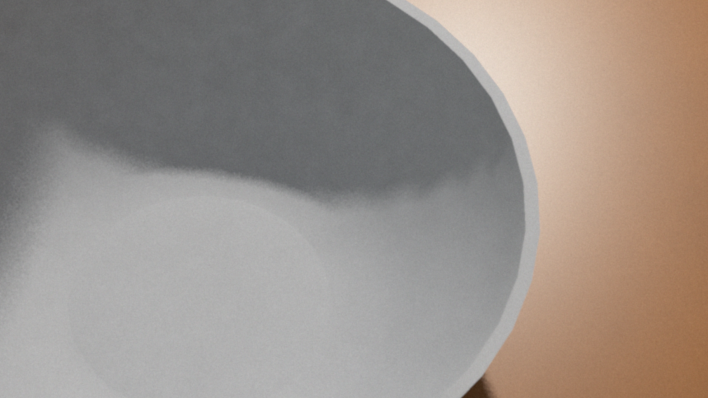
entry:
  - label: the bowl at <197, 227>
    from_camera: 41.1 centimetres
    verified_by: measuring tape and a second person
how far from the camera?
41.1 centimetres.

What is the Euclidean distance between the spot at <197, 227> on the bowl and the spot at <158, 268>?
1.4 centimetres.

